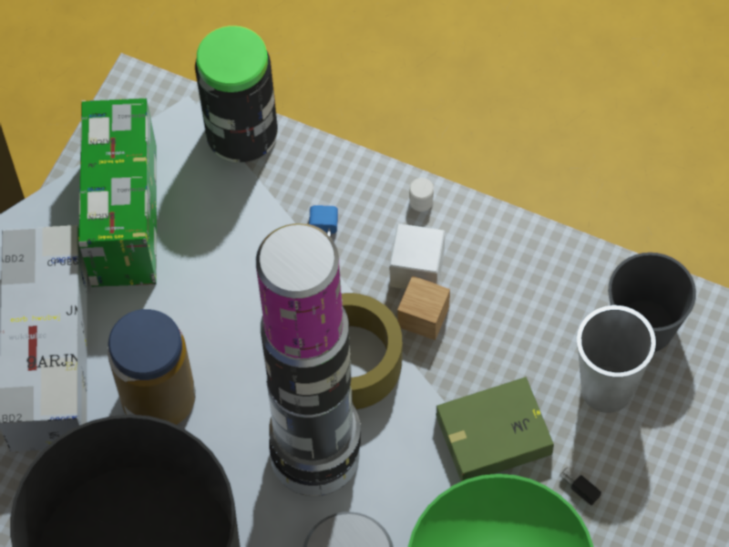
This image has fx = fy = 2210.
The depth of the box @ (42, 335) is 2.09 m.
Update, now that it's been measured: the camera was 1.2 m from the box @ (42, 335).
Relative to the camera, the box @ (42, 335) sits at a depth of 1.2 m.
